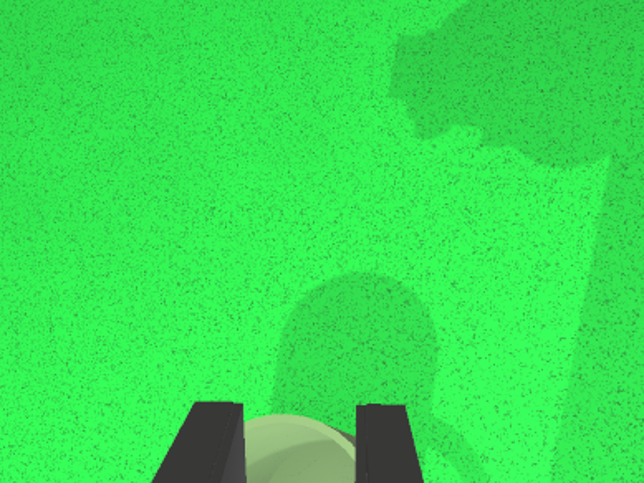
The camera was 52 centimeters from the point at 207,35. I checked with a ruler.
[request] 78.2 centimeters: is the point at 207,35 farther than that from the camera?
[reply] No.
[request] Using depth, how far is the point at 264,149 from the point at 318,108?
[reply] 4.7 centimeters.
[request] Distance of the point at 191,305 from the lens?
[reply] 44.3 centimeters.
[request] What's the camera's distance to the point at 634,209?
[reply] 39 centimeters.
